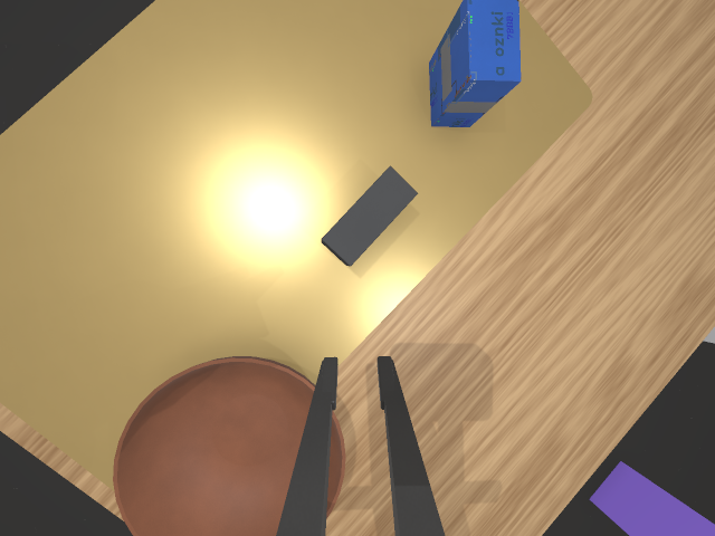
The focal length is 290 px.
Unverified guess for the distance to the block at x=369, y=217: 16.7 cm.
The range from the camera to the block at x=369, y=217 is 24.2 cm.
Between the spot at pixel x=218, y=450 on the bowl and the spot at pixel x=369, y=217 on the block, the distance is 26.9 cm.
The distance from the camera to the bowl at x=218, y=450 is 28.1 cm.
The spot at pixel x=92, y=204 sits 26.4 cm from the camera.
